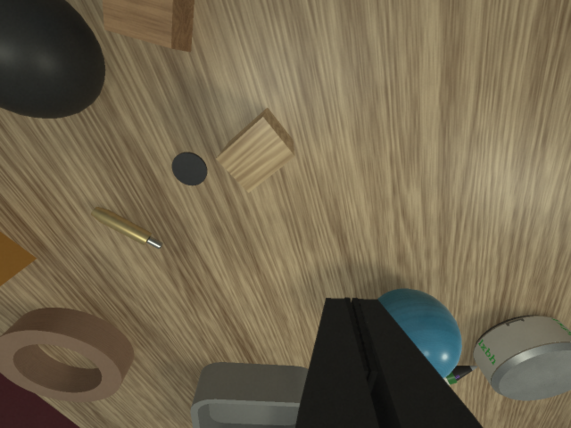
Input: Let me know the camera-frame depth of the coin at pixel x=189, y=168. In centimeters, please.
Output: 17.3 centimeters
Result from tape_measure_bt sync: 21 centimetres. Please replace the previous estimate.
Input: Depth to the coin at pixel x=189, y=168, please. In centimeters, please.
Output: 21 centimeters
